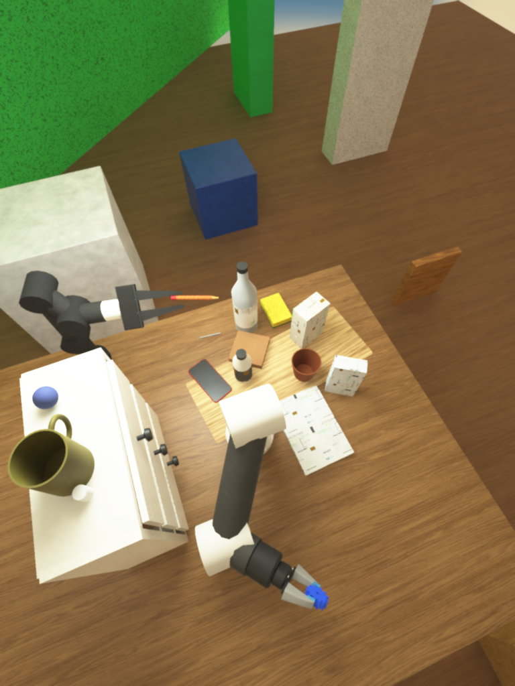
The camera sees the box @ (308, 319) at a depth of 103.9 cm.
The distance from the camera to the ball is 64.4 cm.
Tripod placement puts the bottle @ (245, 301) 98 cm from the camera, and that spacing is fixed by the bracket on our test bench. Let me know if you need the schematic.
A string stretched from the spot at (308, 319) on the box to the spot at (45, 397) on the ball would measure 63.3 cm.
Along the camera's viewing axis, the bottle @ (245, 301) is 98 cm out.
